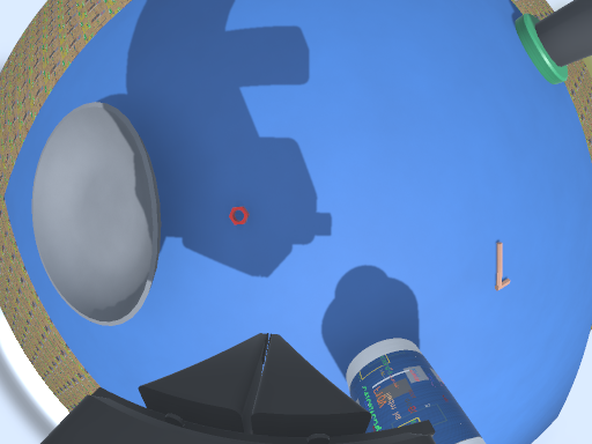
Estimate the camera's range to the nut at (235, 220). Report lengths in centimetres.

12.7

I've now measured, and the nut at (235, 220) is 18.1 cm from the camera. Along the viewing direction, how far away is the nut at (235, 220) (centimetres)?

18.1

